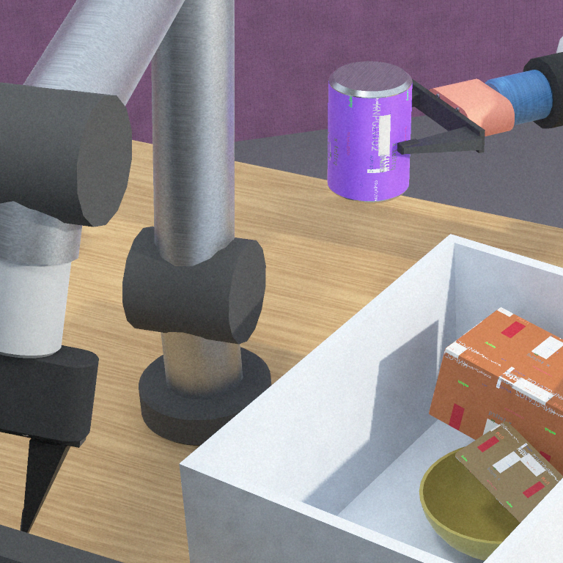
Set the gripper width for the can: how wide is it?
Around 0.07 m across.
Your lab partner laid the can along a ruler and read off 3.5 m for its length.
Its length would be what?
That 3.5 m doesn't fit this picture. I'd estimate 0.13 m.
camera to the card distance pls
Somewhere near 1.65 m.
